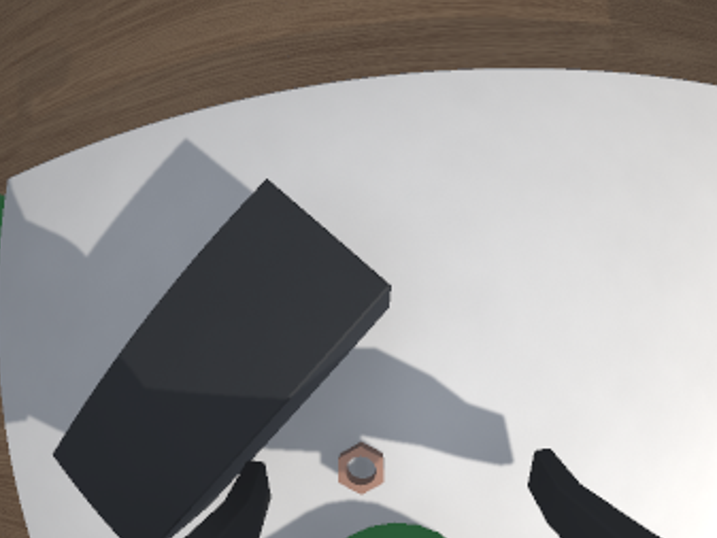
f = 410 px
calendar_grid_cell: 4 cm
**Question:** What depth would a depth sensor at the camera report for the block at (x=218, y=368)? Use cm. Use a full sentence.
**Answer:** Relative to the camera, the block at (x=218, y=368) sits at a depth of 9.7 centimetres.

